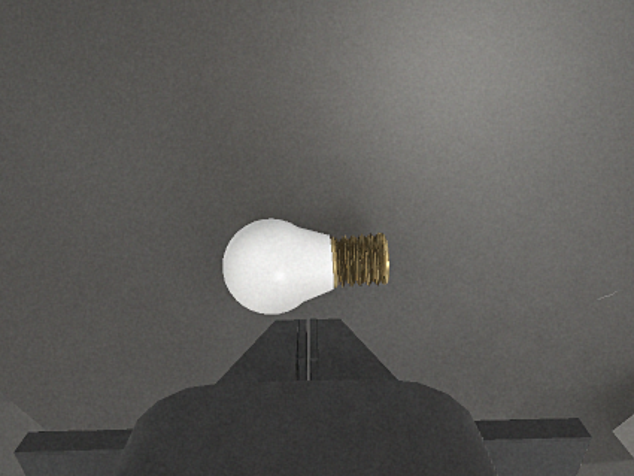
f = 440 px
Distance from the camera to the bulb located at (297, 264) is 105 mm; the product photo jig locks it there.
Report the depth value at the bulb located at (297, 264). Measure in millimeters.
105 mm
